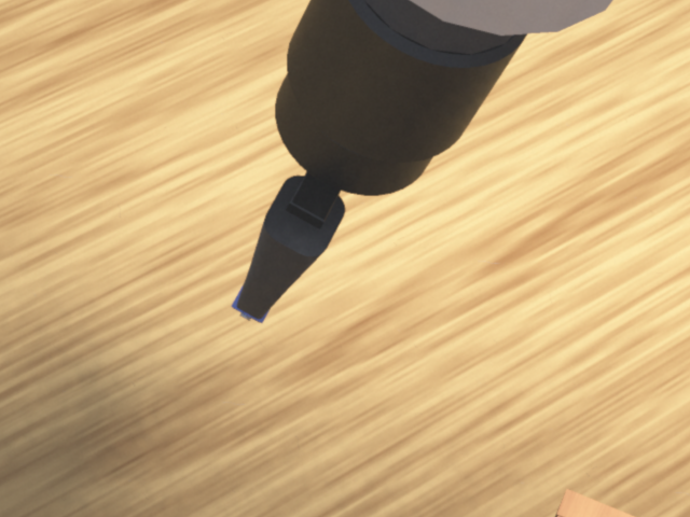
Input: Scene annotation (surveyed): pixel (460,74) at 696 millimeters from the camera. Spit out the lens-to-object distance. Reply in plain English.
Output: The camera sees pixel (460,74) at a depth of 696 millimeters.
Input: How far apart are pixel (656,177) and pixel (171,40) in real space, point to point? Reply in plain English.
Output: The segment joining pixel (656,177) and pixel (171,40) has a length of 262 millimeters.
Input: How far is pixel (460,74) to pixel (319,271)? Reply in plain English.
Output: A string stretched from pixel (460,74) to pixel (319,271) would measure 367 millimeters.
